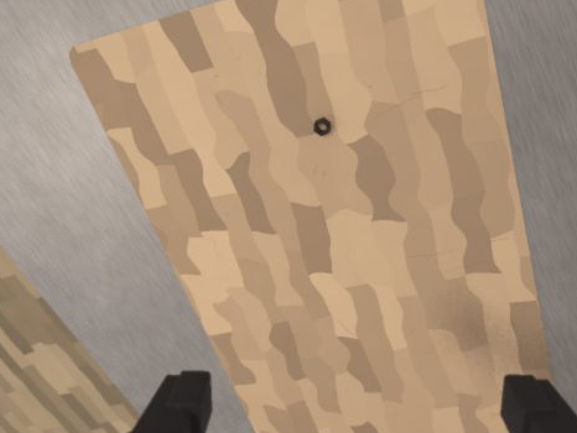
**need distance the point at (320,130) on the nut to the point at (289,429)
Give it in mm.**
Approx. 295 mm.

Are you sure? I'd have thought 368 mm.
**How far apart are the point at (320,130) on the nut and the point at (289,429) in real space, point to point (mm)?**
Approx. 295 mm.

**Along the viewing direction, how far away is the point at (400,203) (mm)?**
Approx. 393 mm.

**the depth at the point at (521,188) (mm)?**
Approx. 365 mm.

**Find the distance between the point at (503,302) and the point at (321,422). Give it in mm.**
Approx. 204 mm.

